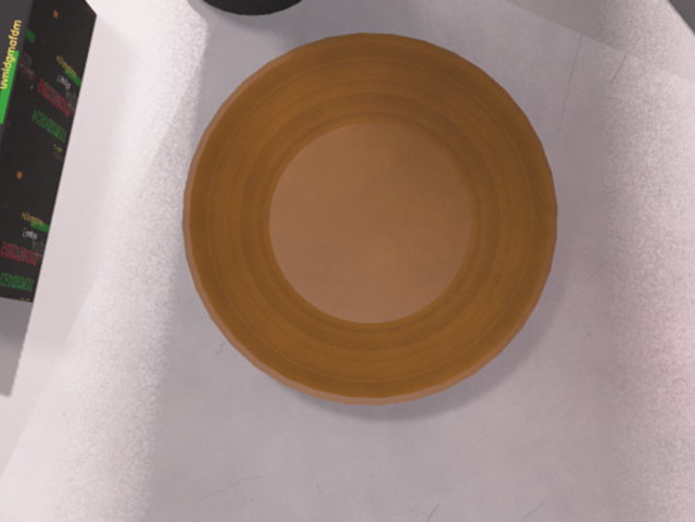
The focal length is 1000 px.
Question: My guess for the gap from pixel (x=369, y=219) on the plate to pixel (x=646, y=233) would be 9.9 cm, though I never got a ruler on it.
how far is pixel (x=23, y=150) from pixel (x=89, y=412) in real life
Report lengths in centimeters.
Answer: 11.7 cm

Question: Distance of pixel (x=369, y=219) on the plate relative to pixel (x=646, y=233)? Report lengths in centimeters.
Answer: 12.3 cm

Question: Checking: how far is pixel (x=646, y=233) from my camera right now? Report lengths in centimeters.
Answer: 44 cm

